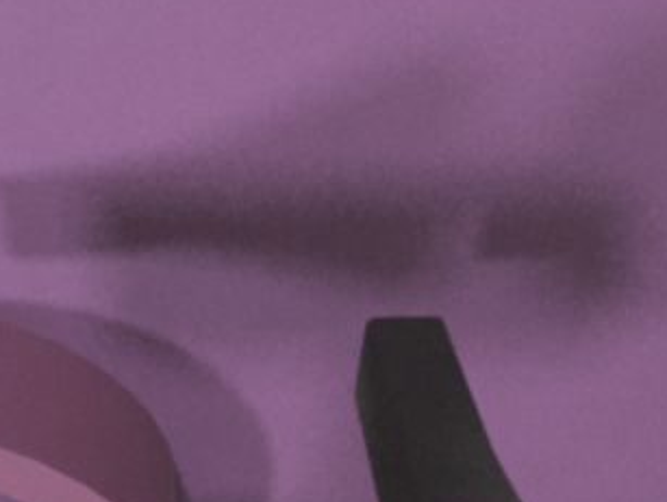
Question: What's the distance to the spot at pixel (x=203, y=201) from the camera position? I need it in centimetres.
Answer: 12 cm

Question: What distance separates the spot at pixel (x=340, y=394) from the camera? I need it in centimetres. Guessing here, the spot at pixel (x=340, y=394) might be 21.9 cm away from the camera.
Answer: 15.2 cm

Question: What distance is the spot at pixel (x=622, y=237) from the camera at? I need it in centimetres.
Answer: 13.5 cm

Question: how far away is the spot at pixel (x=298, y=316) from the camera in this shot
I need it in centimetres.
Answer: 13.8 cm

